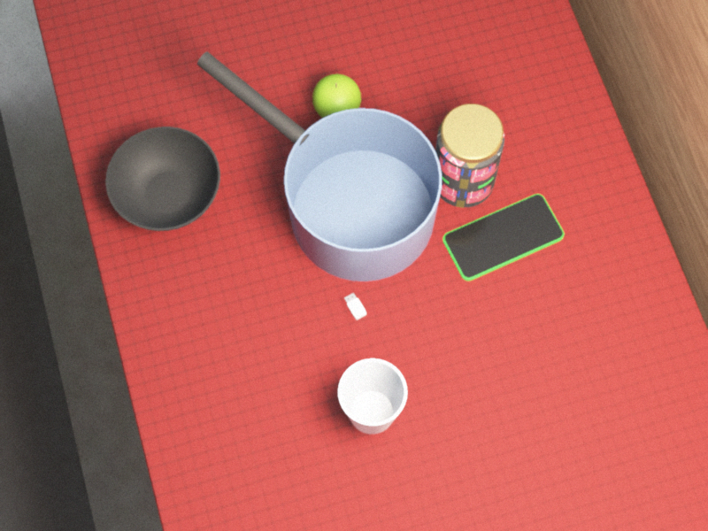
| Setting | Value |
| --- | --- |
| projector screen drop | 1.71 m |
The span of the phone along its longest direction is 0.15 m.
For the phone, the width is 0.07 m.
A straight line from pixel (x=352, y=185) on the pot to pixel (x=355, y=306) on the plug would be 0.18 m long.
